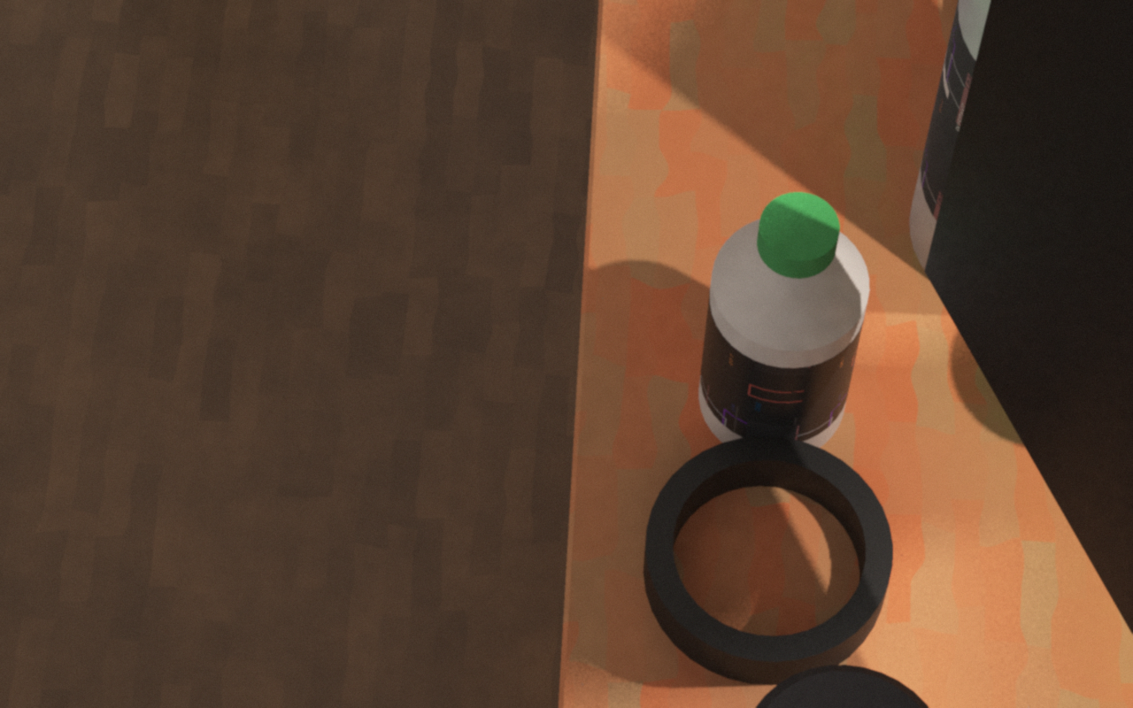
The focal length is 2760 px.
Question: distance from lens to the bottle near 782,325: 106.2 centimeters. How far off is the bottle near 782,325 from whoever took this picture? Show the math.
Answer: Depth = 106.2 cm, as given
There's nothing to calculate: the depth is 106.2 cm.
